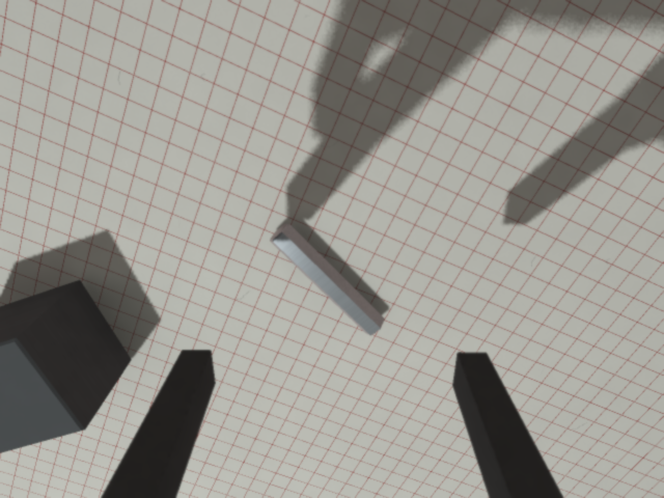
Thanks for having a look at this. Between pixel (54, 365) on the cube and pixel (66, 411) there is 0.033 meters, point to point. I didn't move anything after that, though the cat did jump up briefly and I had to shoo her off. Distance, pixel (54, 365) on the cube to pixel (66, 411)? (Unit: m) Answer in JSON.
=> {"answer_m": 0.033}
